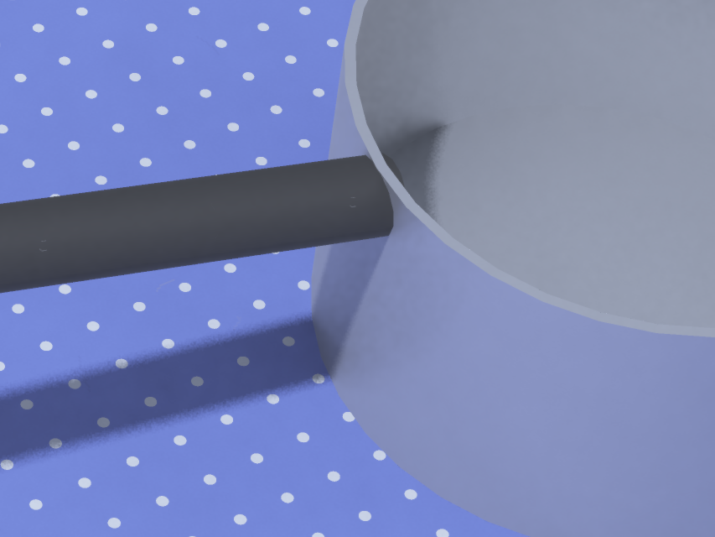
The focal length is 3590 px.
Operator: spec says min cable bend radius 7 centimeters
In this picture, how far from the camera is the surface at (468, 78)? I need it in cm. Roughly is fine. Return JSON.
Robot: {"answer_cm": 105}
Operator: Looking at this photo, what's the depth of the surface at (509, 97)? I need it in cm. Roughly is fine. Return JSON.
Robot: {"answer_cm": 106}
